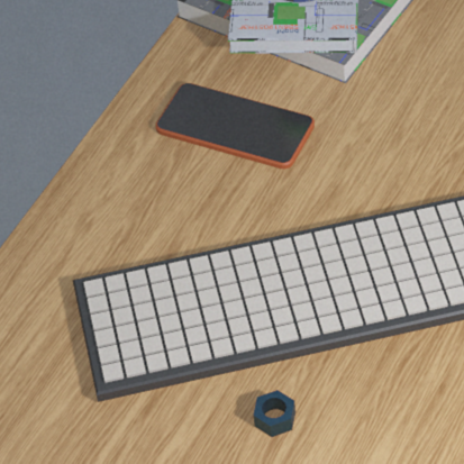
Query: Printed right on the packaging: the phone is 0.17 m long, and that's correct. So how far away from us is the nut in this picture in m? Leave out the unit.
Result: 2
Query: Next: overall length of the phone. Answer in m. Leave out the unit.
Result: 0.17
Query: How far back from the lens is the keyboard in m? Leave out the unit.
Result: 2.09
